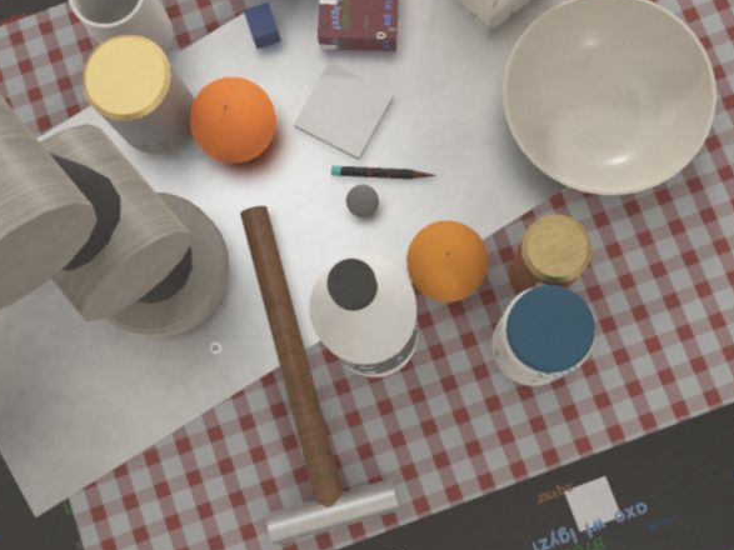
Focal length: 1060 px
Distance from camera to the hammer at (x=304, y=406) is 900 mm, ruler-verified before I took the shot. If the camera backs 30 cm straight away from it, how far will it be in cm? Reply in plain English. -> That would be 120 cm.
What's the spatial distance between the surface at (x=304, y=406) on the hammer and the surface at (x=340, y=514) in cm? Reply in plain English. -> It comes to 9.4 cm.
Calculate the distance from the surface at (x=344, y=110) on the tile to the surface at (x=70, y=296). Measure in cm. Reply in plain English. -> 33.5 cm
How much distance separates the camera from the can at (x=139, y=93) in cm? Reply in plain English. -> The depth is 86.3 cm.
